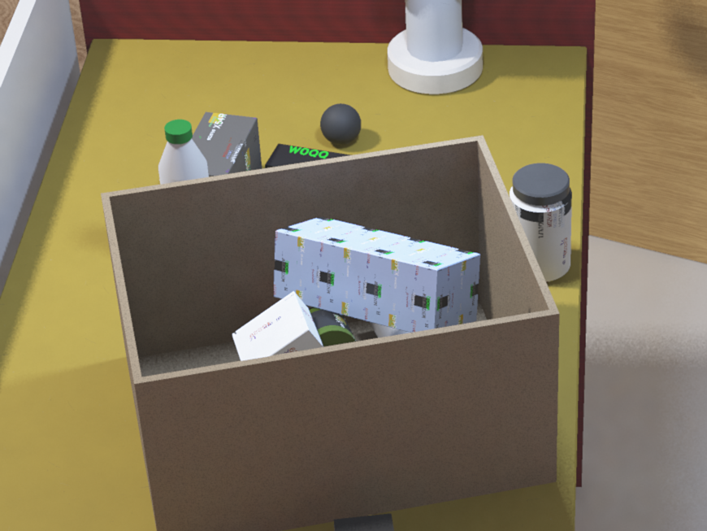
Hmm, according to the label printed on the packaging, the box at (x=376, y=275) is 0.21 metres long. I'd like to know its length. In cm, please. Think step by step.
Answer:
Physical span ≈ 21.0 cm, as given
Answer: 21.0 cm
